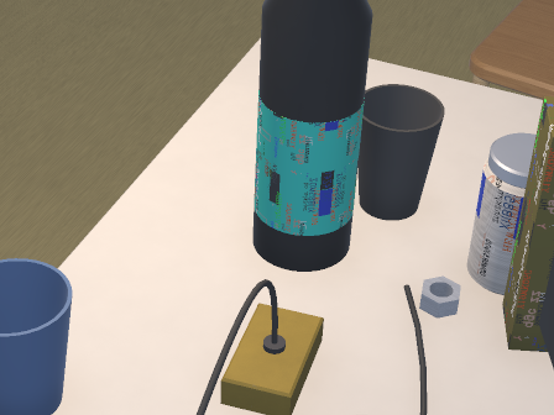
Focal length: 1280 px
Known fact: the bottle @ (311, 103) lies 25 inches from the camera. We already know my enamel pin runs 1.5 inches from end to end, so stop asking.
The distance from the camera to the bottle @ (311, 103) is 25 inches.
